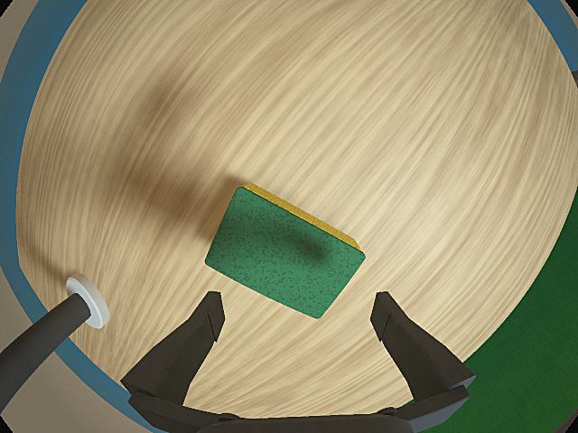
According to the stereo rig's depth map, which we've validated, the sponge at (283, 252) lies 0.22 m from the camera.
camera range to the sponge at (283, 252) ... 0.22 m.
